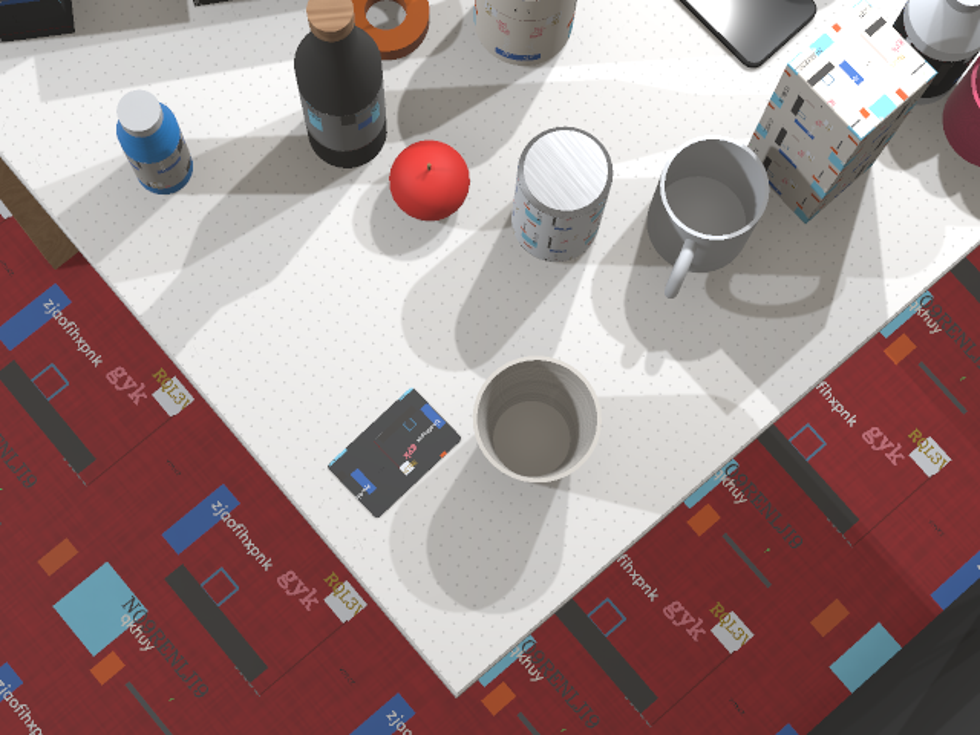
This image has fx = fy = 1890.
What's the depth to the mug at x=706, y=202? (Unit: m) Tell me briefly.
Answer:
About 1.42 metres.
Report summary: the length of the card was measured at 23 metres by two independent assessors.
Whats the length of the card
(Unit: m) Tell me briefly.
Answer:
About 0.08 metres, going by the photo. Is 23 metres a typo?
